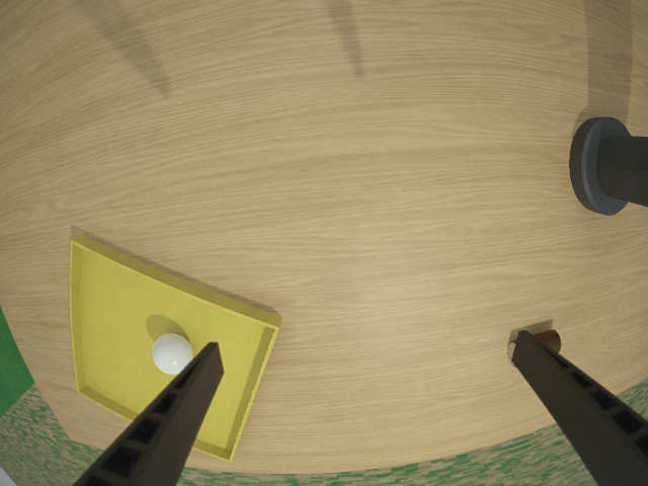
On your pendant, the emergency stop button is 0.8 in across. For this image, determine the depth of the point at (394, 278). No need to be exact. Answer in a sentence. I'd estimate 10 in.
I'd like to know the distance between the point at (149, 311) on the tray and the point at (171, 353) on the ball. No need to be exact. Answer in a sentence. The distance is about 2 in.
